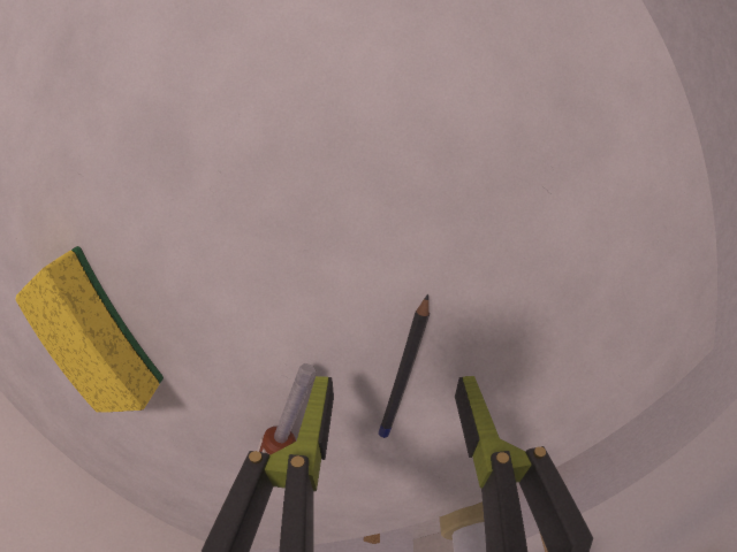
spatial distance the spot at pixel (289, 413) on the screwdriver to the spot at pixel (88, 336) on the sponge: 13.4 cm
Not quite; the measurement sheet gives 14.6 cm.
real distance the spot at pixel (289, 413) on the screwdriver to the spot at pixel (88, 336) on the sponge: 14.6 cm
